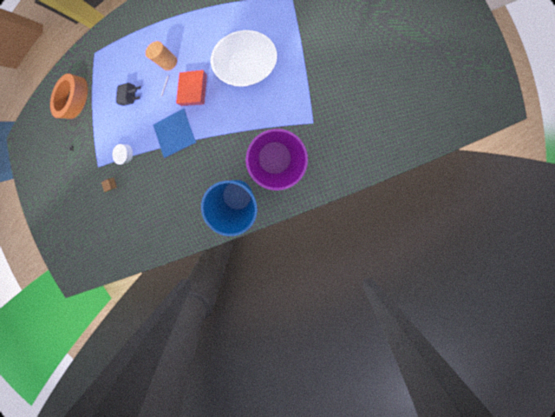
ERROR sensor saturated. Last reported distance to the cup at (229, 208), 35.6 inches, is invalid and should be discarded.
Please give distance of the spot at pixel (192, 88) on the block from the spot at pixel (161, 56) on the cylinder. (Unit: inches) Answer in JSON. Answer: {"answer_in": 3.3}
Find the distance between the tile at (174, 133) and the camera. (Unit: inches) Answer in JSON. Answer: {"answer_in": 13.8}
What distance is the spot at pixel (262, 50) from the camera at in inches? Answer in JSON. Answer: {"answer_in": 12.3}
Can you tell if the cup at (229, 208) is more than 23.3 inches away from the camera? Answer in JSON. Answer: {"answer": false}
